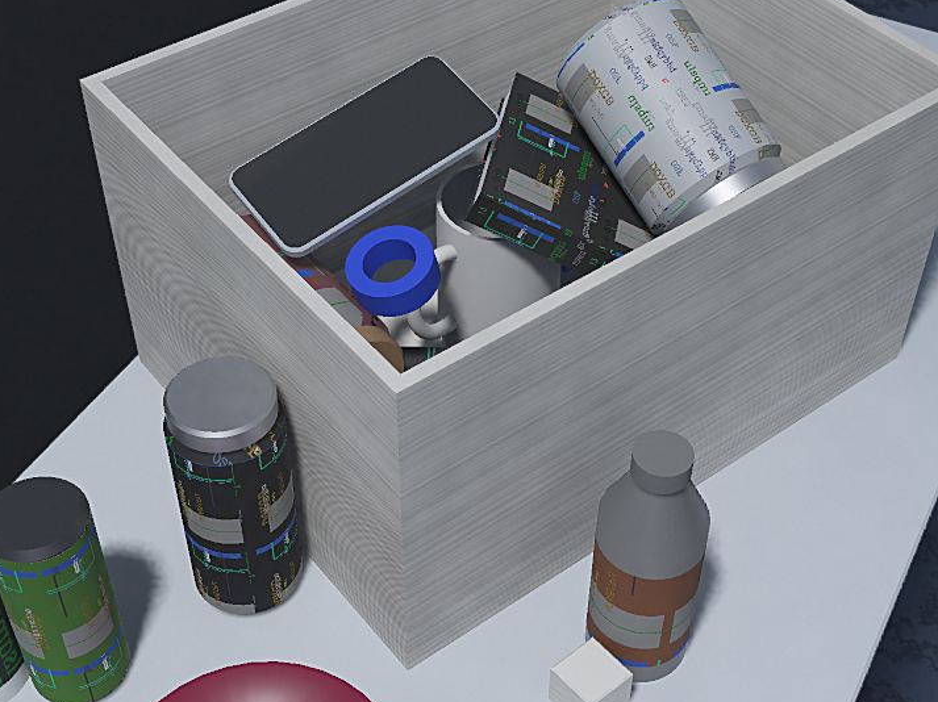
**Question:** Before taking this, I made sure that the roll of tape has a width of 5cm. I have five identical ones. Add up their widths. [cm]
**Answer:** 25 cm

